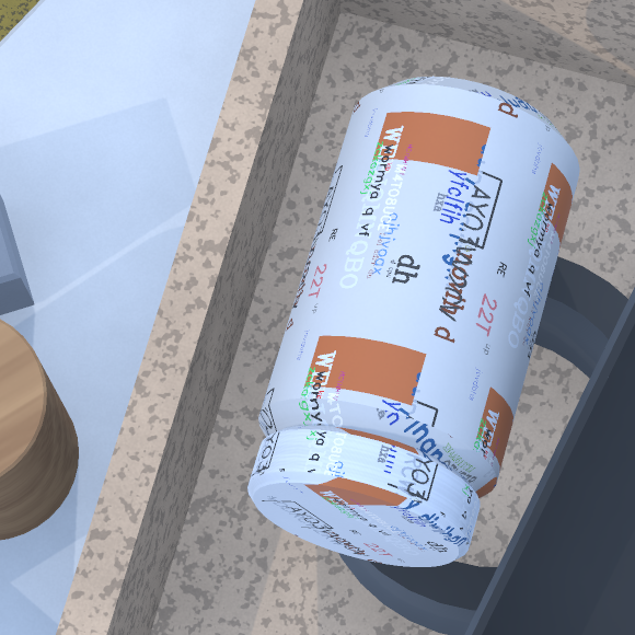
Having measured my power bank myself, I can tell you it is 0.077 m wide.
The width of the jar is 0.059 m.
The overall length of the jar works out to 0.122 m.
